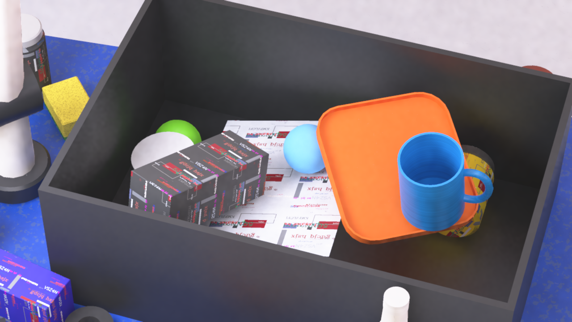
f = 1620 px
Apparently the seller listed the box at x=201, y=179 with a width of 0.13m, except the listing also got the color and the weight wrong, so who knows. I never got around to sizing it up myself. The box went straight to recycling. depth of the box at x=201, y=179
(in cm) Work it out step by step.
Actual size ~ 9.8 cm
Edge pixels: (185, 148), (214, 217)
Size in the image = sqrt((214 - 185)**2 + (217 - 148)**2) = 75 px
Distance from the camera = focal length * actual size / size in the image = 1620 * 9.8 / 75 = 211.7 cm
